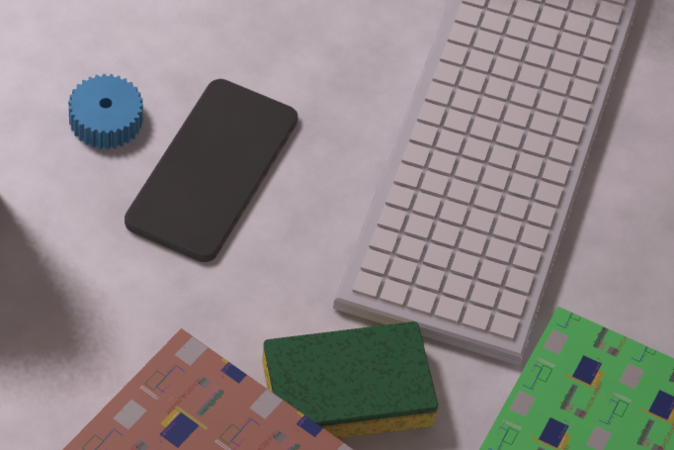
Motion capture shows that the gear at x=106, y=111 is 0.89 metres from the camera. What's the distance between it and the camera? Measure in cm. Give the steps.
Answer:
Depth = 89.0 cm, as given
There's nothing to calculate: the depth is 89.0 cm.
